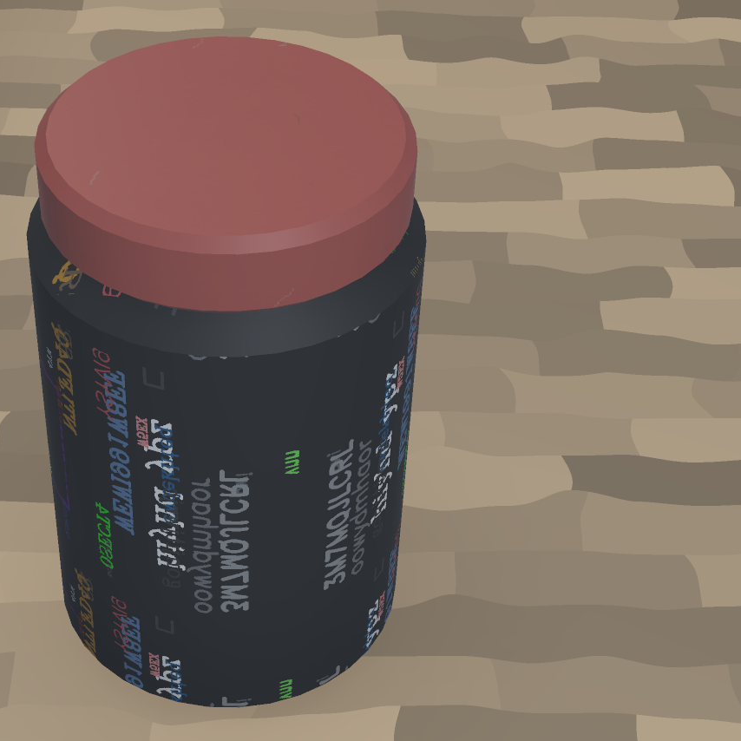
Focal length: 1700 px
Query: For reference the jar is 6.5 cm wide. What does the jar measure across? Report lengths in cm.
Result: 6.5 cm wide.
